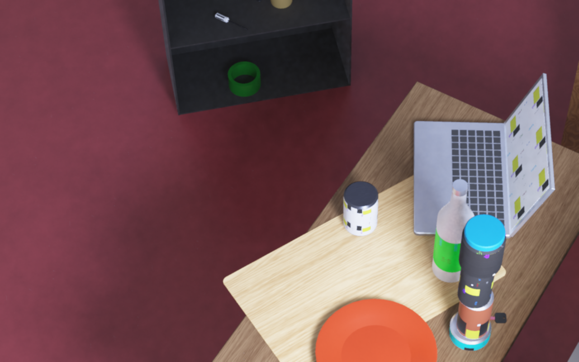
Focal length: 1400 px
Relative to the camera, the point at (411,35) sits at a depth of 4.27 metres.
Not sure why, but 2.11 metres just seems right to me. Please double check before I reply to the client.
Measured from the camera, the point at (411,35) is 4.27 metres away.
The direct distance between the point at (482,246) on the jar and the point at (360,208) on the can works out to 0.45 metres.
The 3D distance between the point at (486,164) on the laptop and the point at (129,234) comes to 1.16 metres.
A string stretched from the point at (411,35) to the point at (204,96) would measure 0.67 metres.
